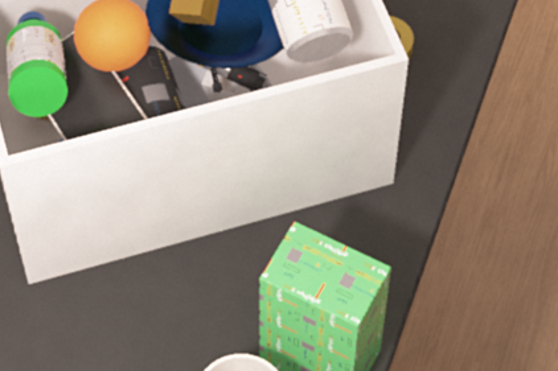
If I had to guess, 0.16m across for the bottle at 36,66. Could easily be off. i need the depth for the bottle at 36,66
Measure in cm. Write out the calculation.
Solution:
Actual size: about 5.3 cm
Opposite edges: (7, 65), (63, 62)
Size in pixels = sqrt((63 - 7)^2 + (65 - 62)^2) = 56 px
Focal length: about 1660 px
Distance = focal length * actual size / size in pixels = 1660 * 5.3 / 56 = 157.1 cm
